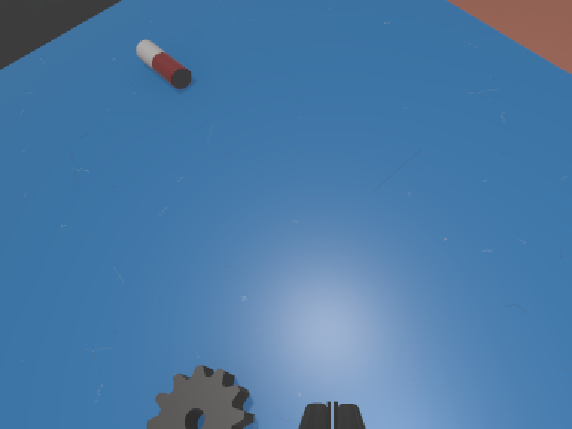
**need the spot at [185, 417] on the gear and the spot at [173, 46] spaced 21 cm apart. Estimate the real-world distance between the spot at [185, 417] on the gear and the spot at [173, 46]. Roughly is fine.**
25 cm

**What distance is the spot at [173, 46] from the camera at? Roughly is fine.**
31 cm.

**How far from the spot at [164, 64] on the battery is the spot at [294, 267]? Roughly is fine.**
About 17 cm.

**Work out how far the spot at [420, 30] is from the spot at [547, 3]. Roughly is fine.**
Looks like 146 cm.

